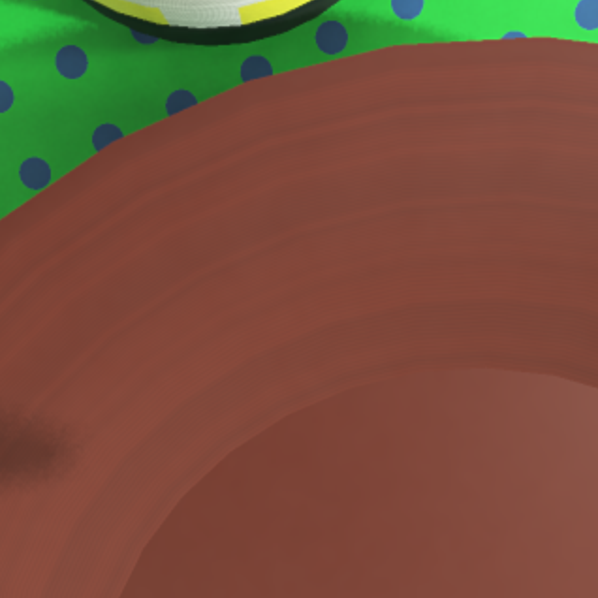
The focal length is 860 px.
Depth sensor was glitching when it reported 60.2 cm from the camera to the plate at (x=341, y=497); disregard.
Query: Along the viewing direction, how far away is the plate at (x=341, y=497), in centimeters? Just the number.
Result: 14.4
